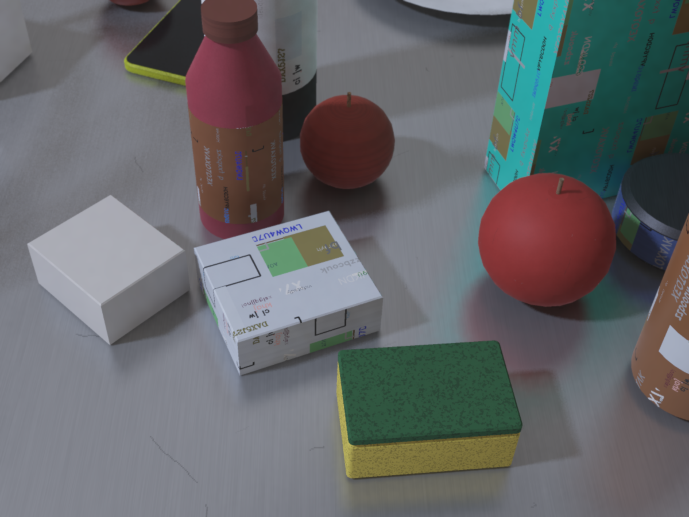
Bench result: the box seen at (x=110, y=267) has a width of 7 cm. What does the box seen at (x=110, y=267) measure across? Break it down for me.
Physical size ≈ 7.0 cm (from the question)
So the width is 7.0 cm.
